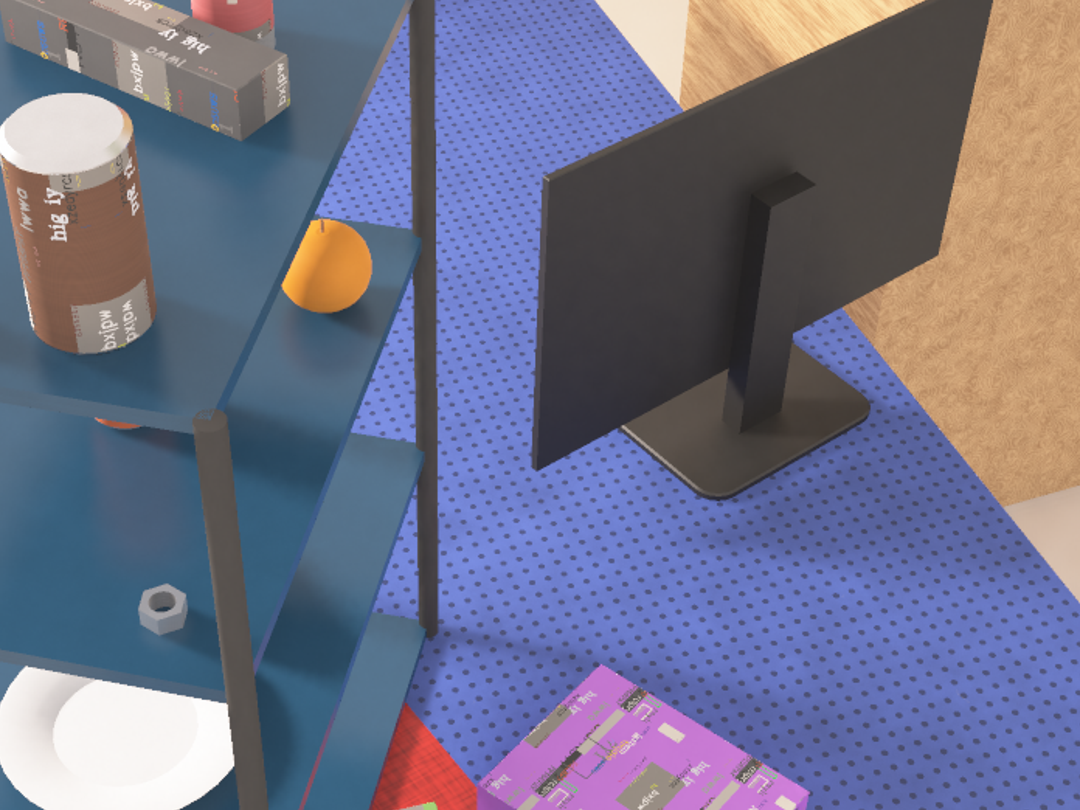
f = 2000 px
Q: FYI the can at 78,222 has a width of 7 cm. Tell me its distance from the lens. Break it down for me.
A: True size = 7.0 cm (as stated)
Edge pixels: (15, 235), (143, 212)
Size in pixels = sqrt((143 - 15)^2 + (235 - 212)^2) = 130 px
Depth = focal length * true size / size in pixels = 2000 * 7.0 / 130 = 107.7 cm
